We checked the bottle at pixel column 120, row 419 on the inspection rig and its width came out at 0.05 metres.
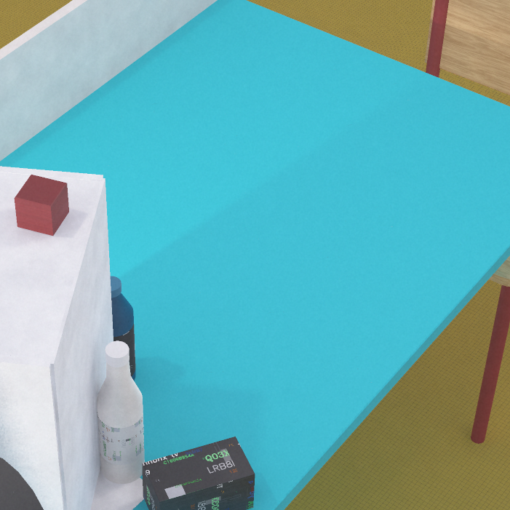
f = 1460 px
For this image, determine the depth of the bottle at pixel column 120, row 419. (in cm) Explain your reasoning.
Physical size = 5.0 cm (as stated)
Edges: (98, 413), (143, 411)
Apparent size = √((143 − 98)² + (413 − 411)²) = 45 px
Depth = focal length × physical size ÷ apparent size = 1460 × 5.0 ÷ 45 = 162.2 cm
